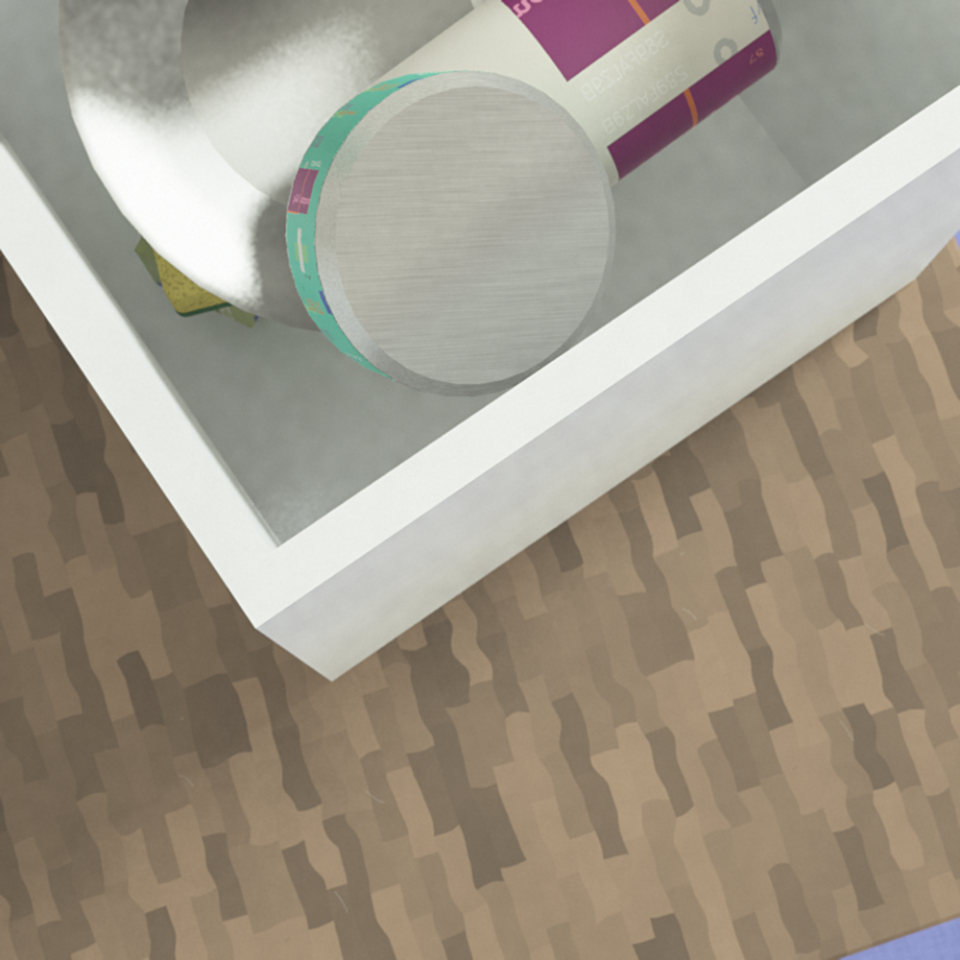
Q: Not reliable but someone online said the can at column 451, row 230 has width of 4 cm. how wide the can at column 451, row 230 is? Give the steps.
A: Distance from the camera ≈ 45.7 cm
Opposite edges: (286, 233), (614, 233)
Size in the image = 614 − 286 = 328 px
Focal length ≈ 1720 px
Actual size = distance from the camera × size in the image ÷ focal length = 45.7 × 328 ÷ 1720 = 8.7 cm
